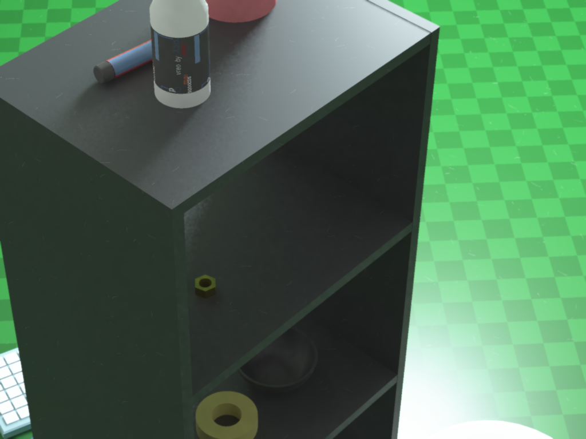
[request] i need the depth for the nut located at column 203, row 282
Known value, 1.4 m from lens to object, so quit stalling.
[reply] 1.4 m.
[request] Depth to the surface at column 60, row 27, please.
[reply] 2.6 m.
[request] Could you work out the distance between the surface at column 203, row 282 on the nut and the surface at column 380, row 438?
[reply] 0.4 m.
